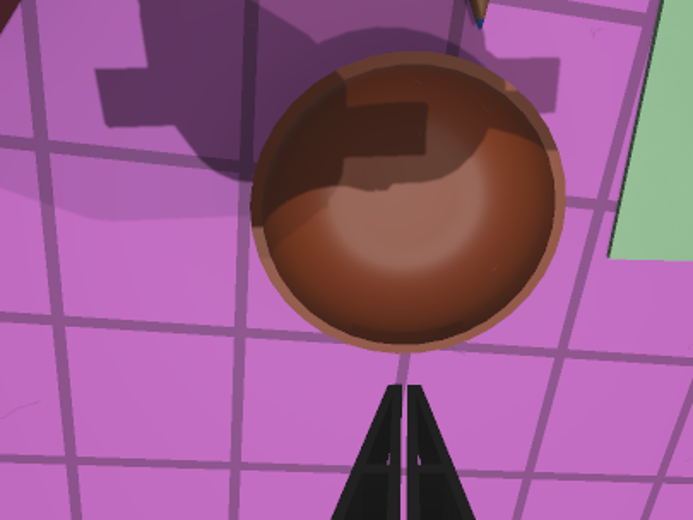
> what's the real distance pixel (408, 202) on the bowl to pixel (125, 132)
roughly 8.3cm
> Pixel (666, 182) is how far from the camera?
roughly 16.6cm
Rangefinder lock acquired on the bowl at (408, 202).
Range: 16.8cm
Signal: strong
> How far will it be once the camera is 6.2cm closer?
10.6cm
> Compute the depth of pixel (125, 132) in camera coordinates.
roughly 16.5cm
